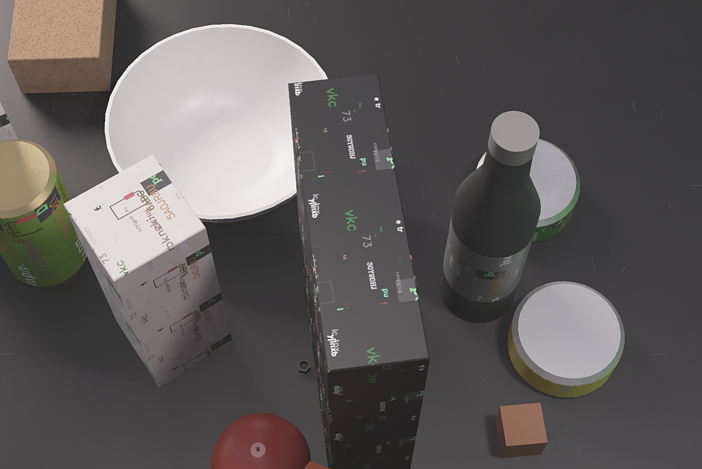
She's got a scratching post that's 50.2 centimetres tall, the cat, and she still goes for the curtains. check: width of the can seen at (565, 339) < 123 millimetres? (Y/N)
Y
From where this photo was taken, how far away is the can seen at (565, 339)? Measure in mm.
Roughly 843 millimetres
